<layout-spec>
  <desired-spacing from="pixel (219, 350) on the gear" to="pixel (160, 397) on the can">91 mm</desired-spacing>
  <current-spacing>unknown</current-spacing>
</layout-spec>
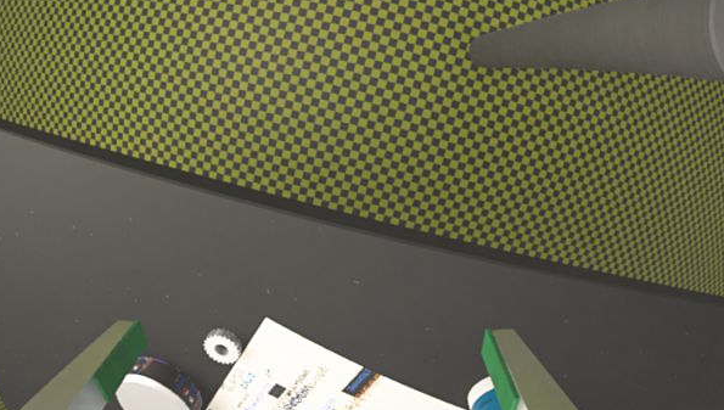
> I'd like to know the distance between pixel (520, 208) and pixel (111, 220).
1066 mm
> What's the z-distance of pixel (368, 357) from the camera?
309 mm
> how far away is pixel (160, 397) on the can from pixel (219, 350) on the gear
79 mm
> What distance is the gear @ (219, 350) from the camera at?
305 mm
